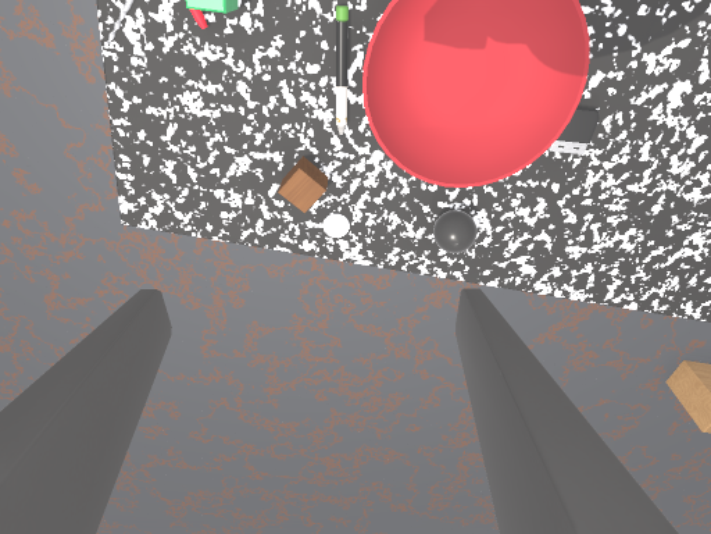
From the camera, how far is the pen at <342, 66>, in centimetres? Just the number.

35.1

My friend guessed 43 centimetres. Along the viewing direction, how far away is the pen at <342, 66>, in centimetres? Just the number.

35.1

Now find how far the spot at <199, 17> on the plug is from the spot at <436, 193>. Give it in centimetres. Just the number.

24

